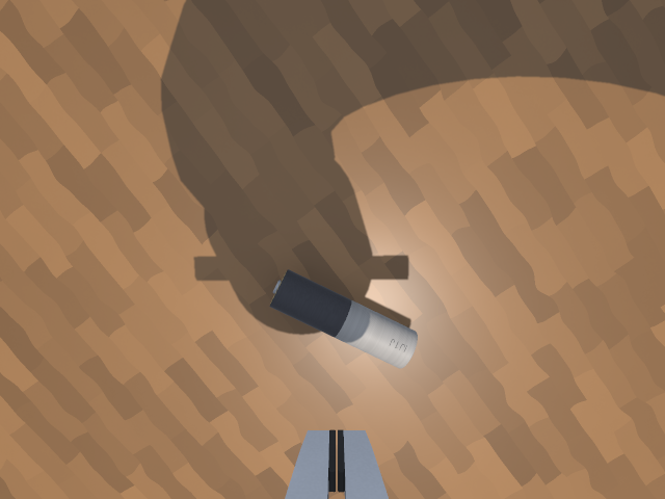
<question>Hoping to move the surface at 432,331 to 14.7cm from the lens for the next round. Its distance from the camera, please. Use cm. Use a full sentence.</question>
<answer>The scene depth at the surface at 432,331 is 18.2 cm.</answer>
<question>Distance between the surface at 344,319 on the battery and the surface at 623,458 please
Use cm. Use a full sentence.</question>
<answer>Taking depth into account, the surface at 344,319 on the battery and the surface at 623,458 are 16.3 cm apart.</answer>
